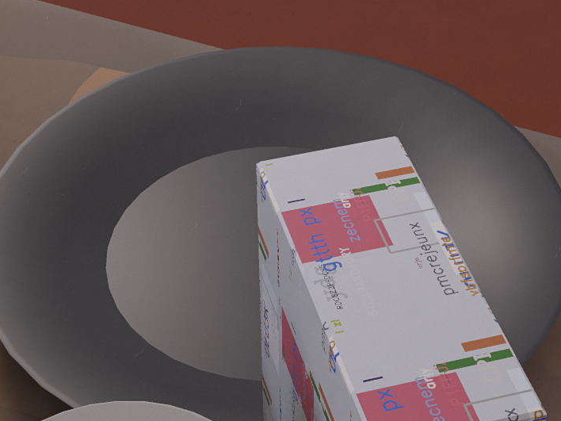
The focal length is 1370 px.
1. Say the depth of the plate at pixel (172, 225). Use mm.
Around 587 mm
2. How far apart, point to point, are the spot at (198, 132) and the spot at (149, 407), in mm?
Around 304 mm
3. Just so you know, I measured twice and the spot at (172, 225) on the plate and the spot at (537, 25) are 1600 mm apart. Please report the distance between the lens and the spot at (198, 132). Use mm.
Around 615 mm
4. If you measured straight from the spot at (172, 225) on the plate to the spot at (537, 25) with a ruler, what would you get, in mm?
1600 mm
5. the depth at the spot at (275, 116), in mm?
Around 622 mm
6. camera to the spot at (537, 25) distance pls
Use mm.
Around 2089 mm
